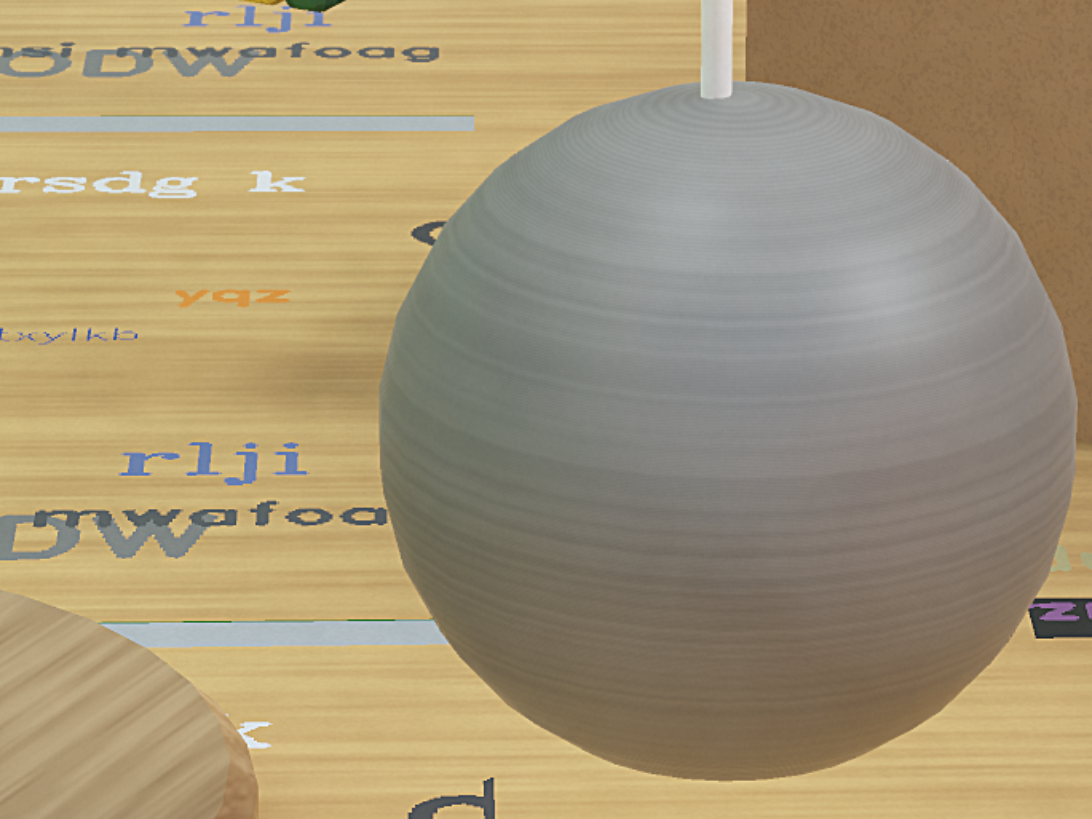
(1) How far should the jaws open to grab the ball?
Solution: 2.6 in.
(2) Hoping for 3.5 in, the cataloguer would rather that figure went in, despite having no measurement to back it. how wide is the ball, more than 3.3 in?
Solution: No.
